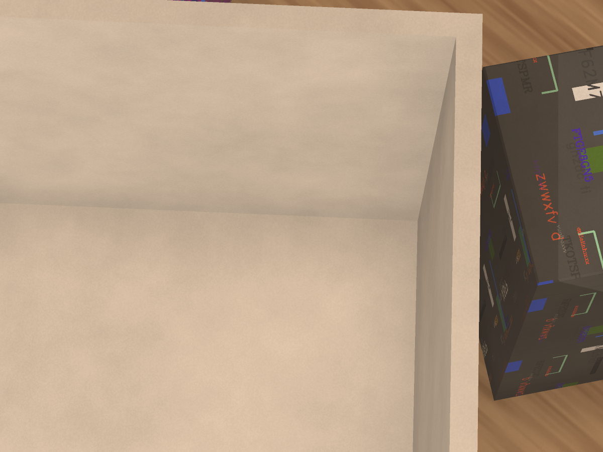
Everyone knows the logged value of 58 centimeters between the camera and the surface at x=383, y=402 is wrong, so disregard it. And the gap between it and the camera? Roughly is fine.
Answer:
Roughly 111 centimeters from the viewpoint.
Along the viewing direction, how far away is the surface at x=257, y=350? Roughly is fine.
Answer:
Depth: 112 centimeters.
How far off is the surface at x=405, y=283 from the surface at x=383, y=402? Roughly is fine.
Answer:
I get 6 centimeters.
